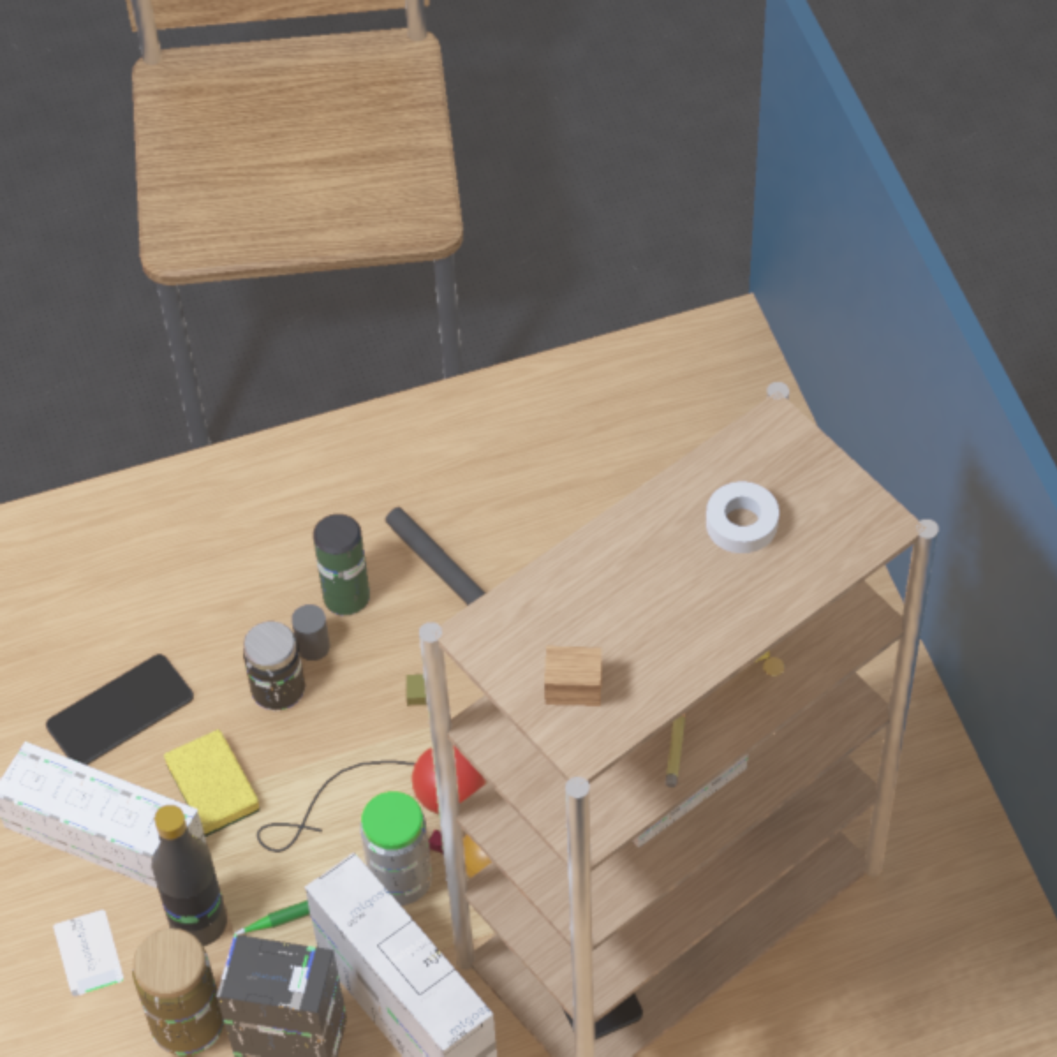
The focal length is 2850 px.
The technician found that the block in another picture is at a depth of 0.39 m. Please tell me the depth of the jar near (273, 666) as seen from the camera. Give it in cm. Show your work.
Real size ≈ 5.6 cm
Opposite edges: (248, 670), (299, 660)
Size in pixels = sqrt((299 - 248)^2 + (670 - 660)^2) = 52 px
Distance = focal length * real size / size in pixels = 2850 * 5.6 / 52 = 306.9 cm
